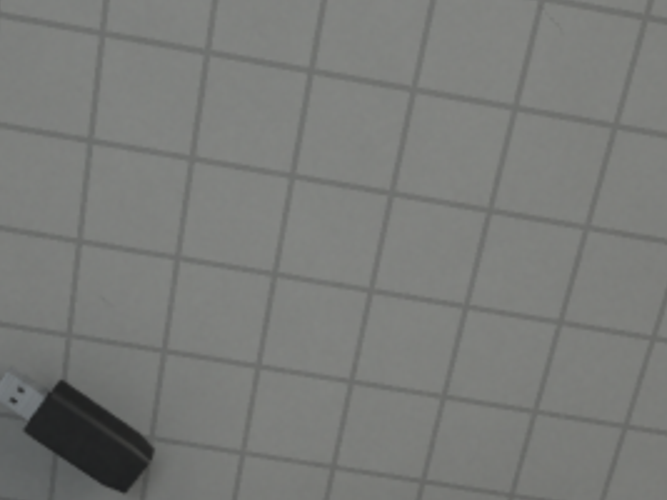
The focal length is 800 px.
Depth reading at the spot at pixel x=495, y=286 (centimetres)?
21.2 cm
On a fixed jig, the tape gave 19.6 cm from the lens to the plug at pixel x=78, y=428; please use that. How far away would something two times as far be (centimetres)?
39.2 cm
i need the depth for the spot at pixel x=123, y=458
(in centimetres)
19.8 cm
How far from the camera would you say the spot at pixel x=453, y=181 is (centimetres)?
20.5 cm
